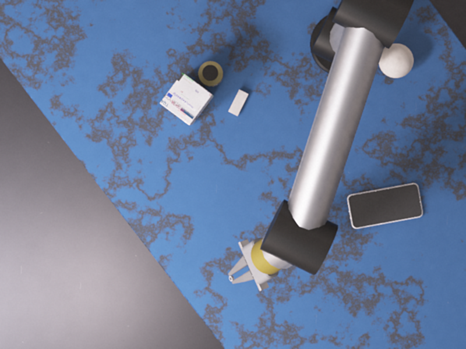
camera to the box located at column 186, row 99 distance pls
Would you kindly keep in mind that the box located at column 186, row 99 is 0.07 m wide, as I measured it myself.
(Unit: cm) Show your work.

Physical size ~ 7.0 cm (from the question)
Edges: (171, 88), (202, 111)
Apparent size = sqrt((202 - 171)**2 + (111 - 88)**2) = 39 px
Focal length ~ 1400 px
Depth = focal length * physical size / apparent size = 1400 * 7.0 / 39 = 251.3 cm
